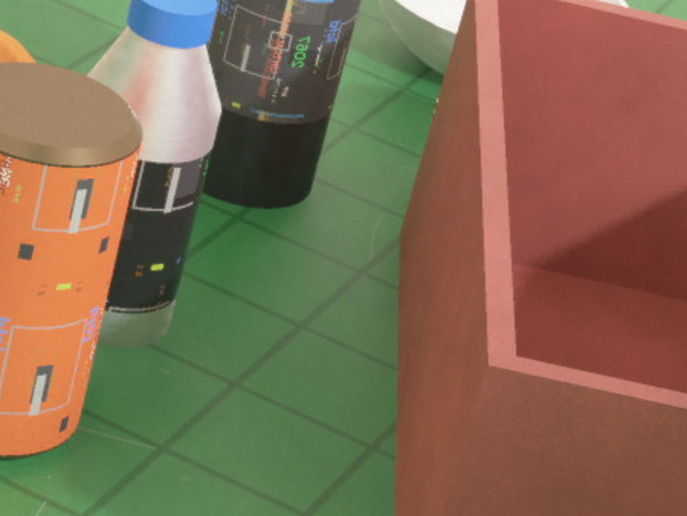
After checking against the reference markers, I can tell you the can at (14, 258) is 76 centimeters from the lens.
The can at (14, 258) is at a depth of 76 centimeters.
